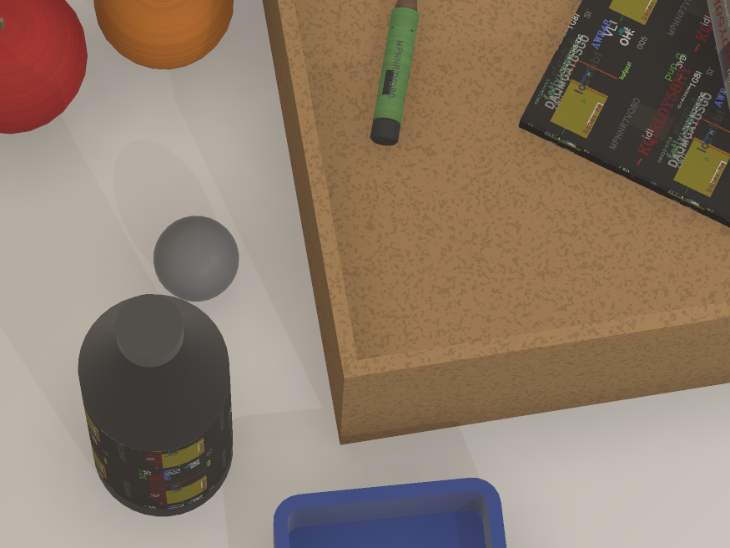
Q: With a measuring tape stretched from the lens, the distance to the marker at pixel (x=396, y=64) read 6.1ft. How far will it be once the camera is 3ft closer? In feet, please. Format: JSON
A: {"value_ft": 3.1}
